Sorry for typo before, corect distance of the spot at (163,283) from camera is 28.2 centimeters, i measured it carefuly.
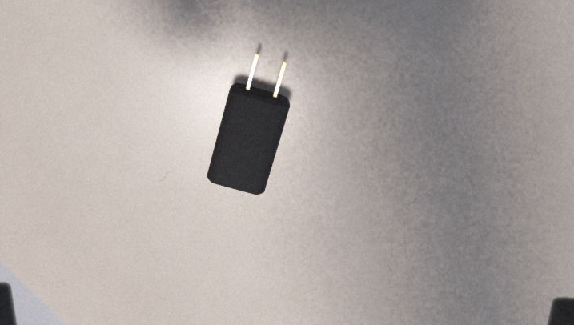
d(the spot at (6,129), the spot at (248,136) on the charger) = 12.2 centimeters
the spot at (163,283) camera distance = 28.2 centimeters
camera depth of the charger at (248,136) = 23.5 centimeters
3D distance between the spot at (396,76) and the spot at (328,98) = 3.3 centimeters
